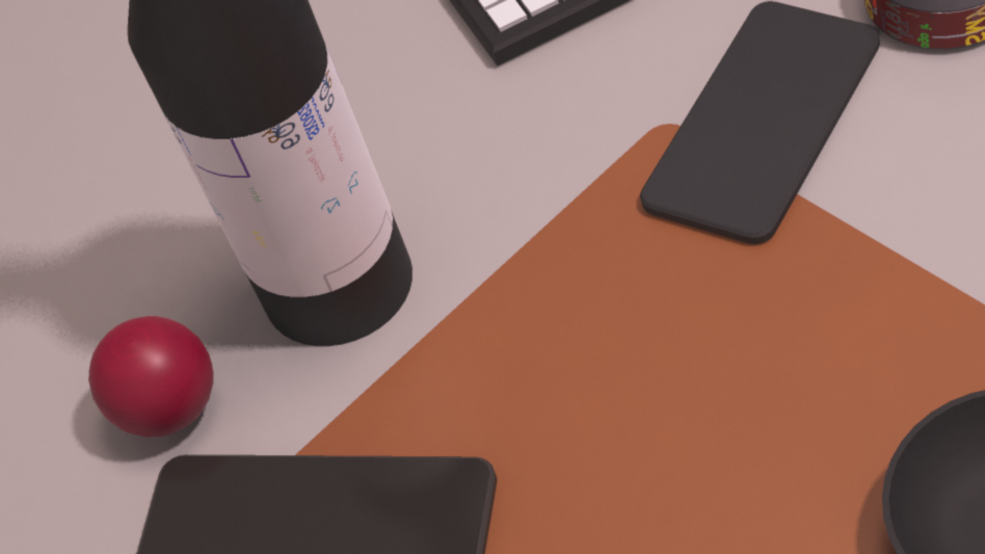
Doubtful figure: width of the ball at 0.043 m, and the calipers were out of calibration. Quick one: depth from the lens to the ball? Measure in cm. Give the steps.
Physical size ≈ 5.6 cm
Opposite edges: (107, 333), (194, 419)
Size in pixels = sqrt((194 - 107)^2 + (419 - 333)^2) = 122 px
Focal length ≈ 1950 px
Depth = focal length * physical size / size in pixels = 1950 * 5.6 / 122 = 89.5 cm
